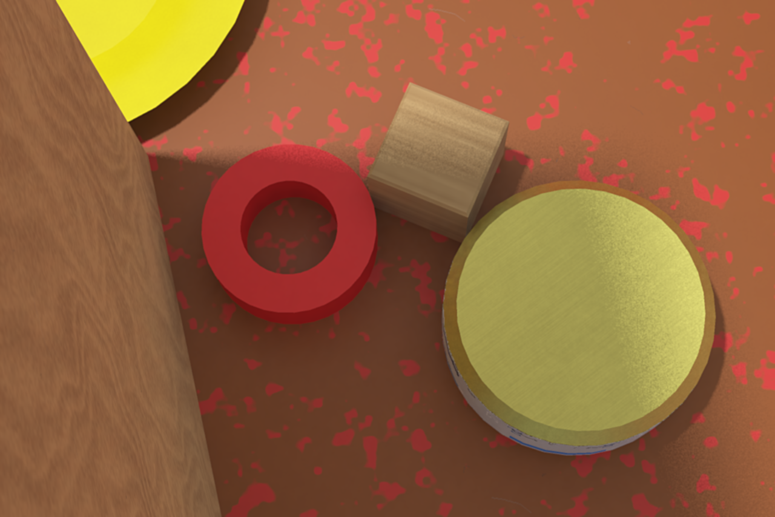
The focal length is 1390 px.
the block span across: 0.038m
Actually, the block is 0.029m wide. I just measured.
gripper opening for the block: 0.029m
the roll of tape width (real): 0.043m
